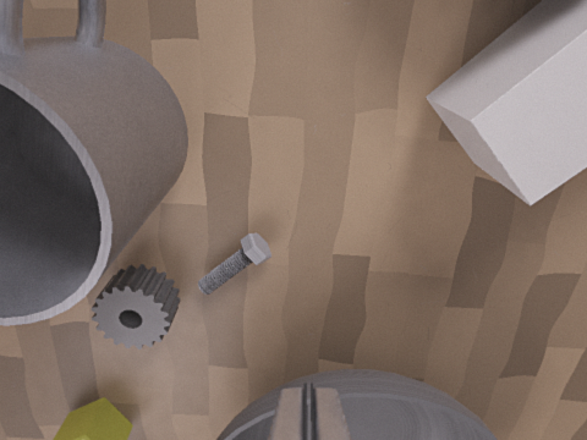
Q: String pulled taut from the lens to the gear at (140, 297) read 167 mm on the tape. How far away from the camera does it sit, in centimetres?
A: The stated value is 16.7 cm.
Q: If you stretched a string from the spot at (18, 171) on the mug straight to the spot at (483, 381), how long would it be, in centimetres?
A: Straight line: 22.6 cm.
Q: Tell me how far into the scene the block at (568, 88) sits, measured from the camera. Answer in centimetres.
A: The depth is 10.7 cm.
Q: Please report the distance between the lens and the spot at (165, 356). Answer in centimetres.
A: The camera is 20.2 cm from the spot at (165, 356).
